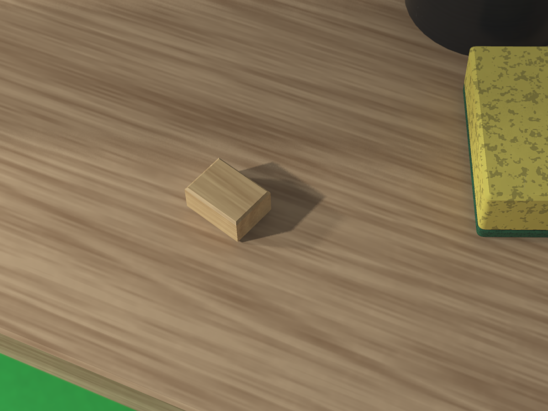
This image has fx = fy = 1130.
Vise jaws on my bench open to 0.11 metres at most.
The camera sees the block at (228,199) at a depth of 0.573 metres.
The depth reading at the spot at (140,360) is 0.542 metres.
